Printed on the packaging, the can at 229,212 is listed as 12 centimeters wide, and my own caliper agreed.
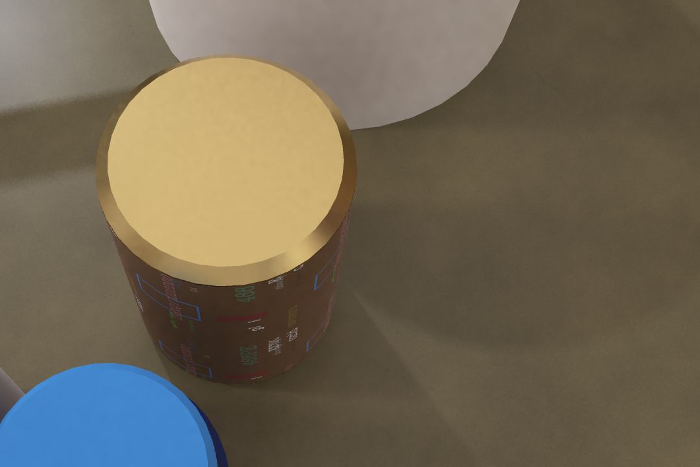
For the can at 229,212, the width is 12 centimeters.
